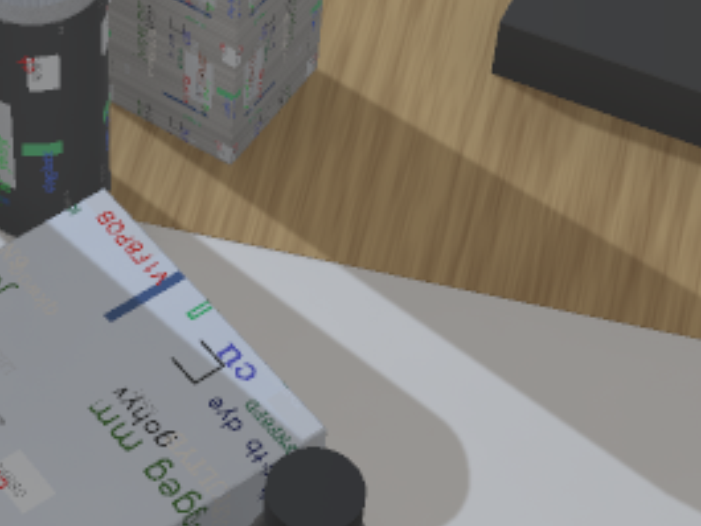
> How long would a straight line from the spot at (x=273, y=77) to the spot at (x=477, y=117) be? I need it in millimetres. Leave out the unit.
88
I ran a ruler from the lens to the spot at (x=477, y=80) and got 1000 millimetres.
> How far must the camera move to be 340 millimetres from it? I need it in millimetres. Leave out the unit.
660
